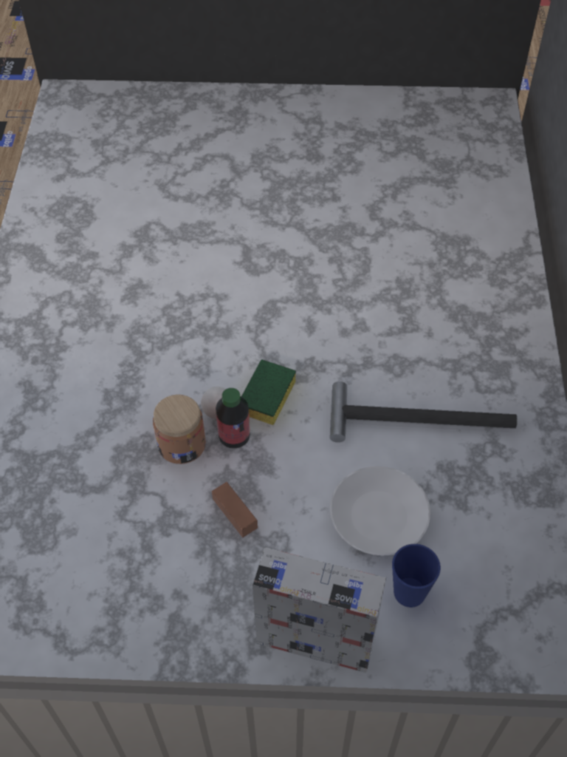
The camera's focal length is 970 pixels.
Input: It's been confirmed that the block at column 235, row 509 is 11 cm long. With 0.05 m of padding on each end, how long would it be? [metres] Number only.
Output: 0.21
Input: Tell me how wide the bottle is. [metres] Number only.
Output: 0.06
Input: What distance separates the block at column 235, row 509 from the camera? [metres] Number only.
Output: 1.86
